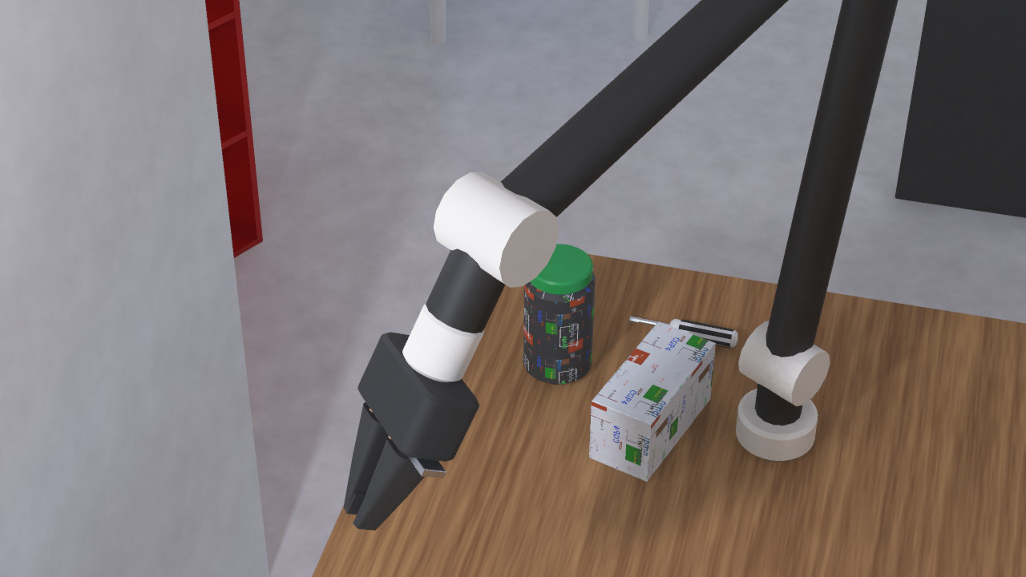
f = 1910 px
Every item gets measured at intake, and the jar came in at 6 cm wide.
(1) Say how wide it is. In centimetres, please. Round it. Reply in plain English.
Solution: According to the information above, 6 cm.
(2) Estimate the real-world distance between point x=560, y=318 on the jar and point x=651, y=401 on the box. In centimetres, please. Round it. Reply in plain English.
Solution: I get 11 cm.
